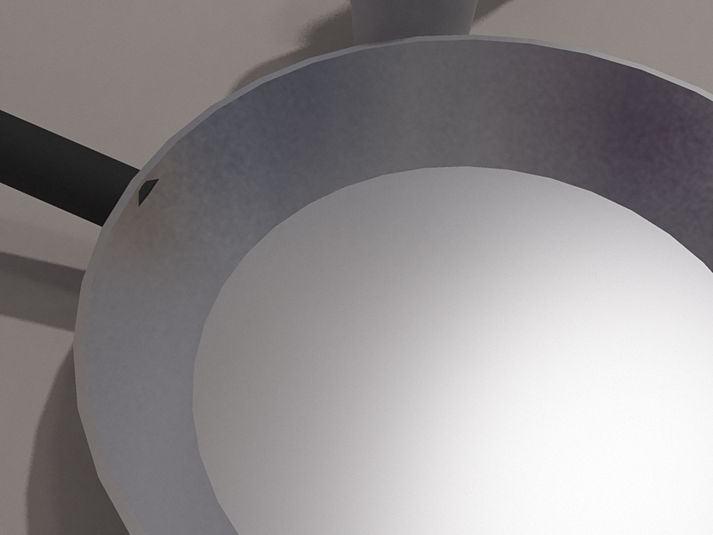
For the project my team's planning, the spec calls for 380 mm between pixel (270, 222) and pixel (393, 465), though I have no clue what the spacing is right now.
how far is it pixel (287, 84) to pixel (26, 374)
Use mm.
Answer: Roughly 131 mm
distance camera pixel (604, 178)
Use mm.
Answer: Roughly 339 mm
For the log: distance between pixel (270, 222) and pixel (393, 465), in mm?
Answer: Roughly 103 mm
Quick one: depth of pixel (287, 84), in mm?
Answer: Roughly 321 mm
